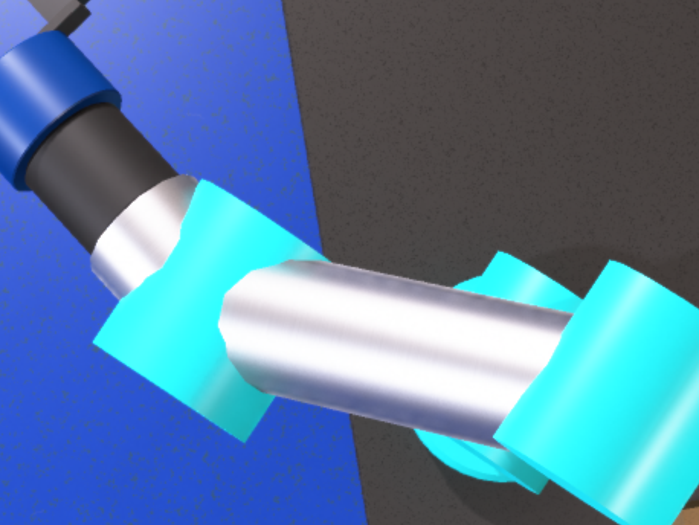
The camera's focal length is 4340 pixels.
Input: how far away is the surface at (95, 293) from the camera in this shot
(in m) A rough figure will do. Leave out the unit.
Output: 3.7
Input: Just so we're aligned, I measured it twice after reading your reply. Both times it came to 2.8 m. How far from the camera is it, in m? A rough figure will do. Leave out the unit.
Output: 2.8
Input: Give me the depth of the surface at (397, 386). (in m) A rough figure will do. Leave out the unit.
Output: 1.7
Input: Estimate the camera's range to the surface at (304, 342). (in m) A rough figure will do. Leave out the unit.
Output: 1.8
